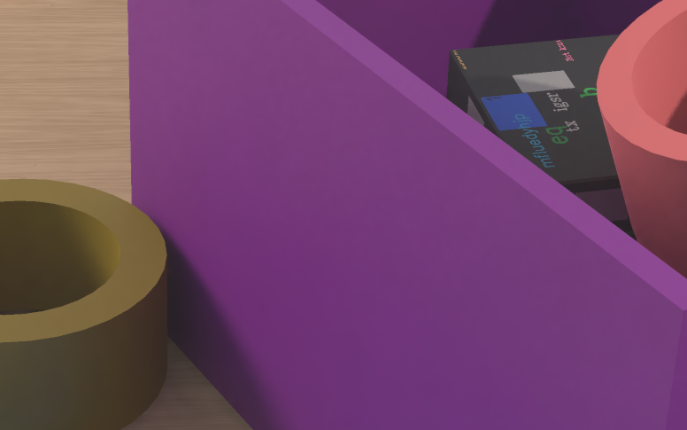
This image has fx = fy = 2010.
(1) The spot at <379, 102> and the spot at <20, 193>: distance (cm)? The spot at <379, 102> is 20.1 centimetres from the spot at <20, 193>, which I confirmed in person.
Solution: 20.1 centimetres.
